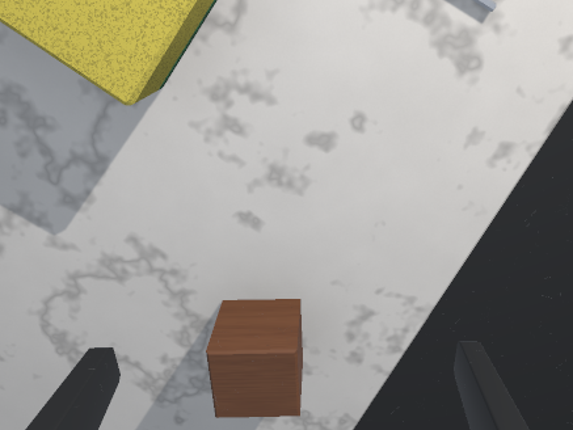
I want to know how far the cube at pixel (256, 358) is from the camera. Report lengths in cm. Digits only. 22.8
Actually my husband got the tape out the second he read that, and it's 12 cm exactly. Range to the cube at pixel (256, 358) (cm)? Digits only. 12
